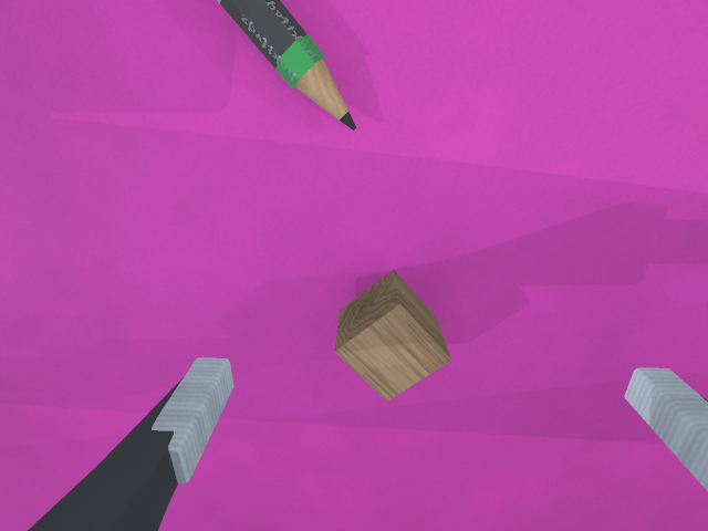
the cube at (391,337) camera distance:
10 centimetres.
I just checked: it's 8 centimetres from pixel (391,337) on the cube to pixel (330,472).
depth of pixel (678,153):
9 centimetres.
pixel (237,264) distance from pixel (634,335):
12 centimetres.
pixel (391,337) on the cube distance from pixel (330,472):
8 centimetres.
